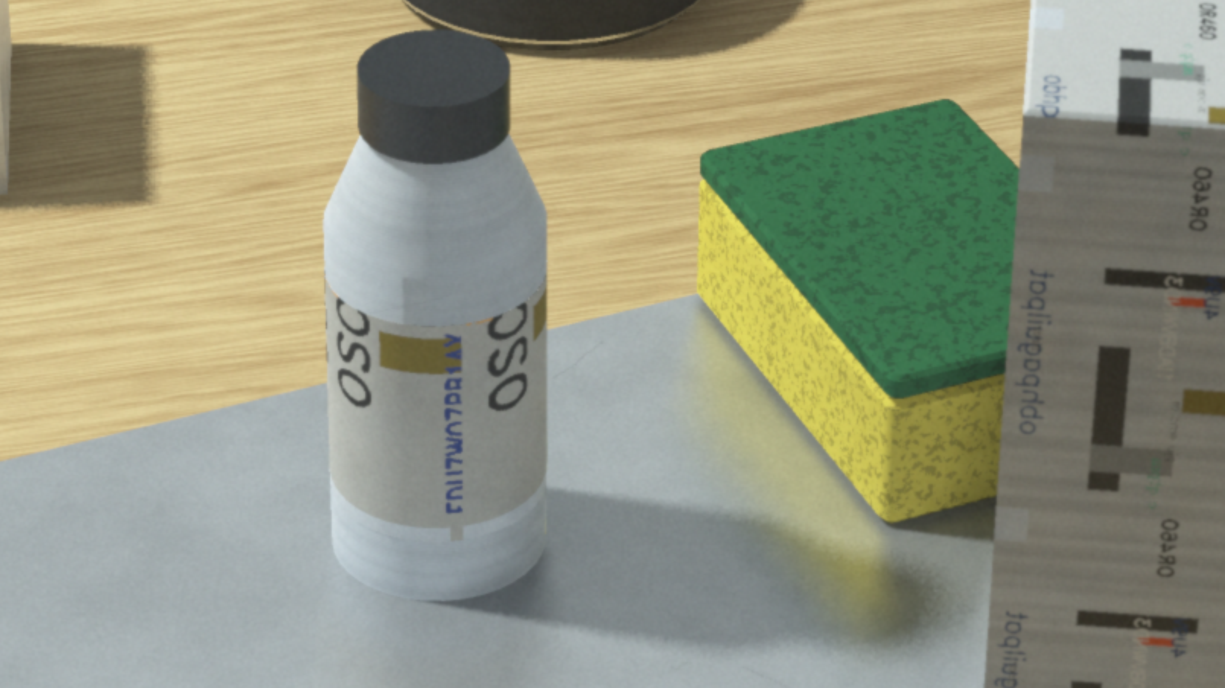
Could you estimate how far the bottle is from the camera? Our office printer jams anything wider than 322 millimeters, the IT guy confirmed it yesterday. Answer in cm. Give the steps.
True span ≈ 11.9 cm
Edges: (435, 29), (435, 600)
Span in pixels = 600 − 29 = 571 px
Focal length ≈ 4490 px
Distance from the camera = focal length × true span ÷ span in pixels = 4490 × 11.9 ÷ 571 = 93.6 cm
